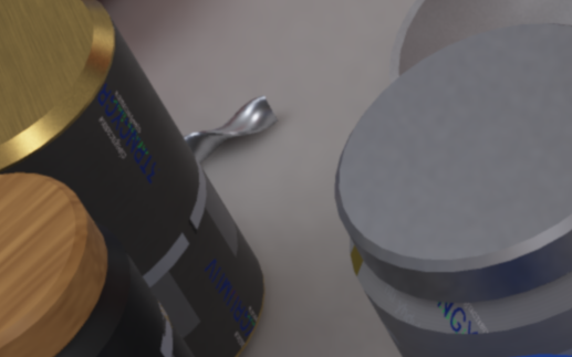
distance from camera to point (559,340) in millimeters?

661 millimetres

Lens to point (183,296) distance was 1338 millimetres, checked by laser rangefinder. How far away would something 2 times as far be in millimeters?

2676 millimetres

